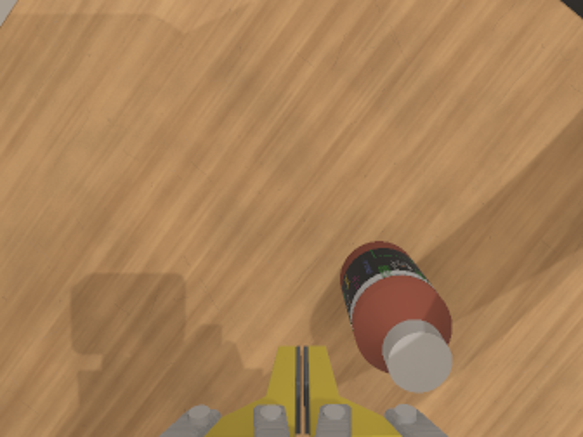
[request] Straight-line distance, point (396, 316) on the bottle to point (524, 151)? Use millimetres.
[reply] about 154mm
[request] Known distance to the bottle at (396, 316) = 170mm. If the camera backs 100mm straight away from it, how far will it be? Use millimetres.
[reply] 270mm
